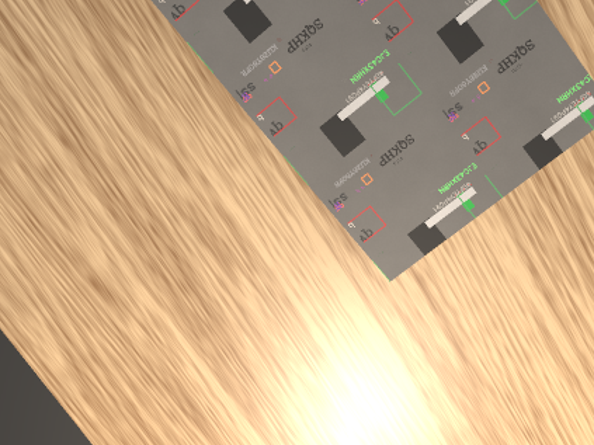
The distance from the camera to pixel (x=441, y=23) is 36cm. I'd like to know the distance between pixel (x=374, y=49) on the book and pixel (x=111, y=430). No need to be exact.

It comes to 26cm.

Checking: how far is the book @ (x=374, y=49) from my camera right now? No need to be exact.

The camera is 36cm from the book @ (x=374, y=49).

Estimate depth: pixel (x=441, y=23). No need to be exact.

According to the information above, 36cm.

